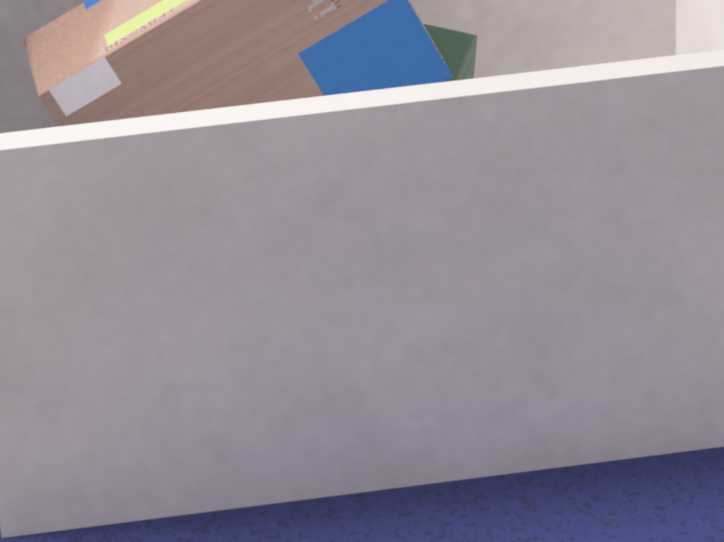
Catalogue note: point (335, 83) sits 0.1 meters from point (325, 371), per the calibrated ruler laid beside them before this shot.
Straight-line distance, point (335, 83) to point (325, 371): 0.1 meters.
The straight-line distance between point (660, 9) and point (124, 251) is 0.3 meters.
